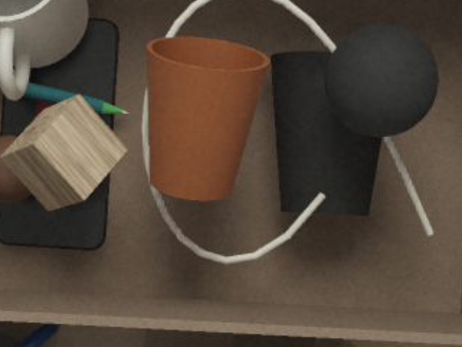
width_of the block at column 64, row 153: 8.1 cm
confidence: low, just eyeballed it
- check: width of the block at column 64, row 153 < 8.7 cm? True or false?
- True
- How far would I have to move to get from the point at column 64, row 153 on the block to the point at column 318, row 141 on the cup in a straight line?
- 16.4 cm
